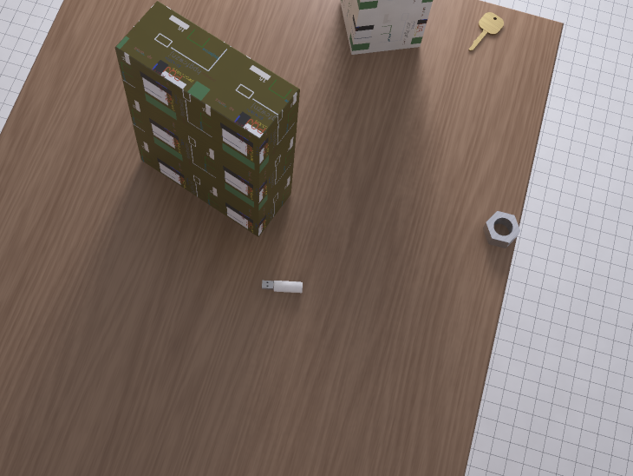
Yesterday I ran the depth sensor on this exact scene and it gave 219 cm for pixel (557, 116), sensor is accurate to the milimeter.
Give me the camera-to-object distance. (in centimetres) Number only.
219
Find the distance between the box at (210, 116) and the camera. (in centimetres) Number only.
98.9
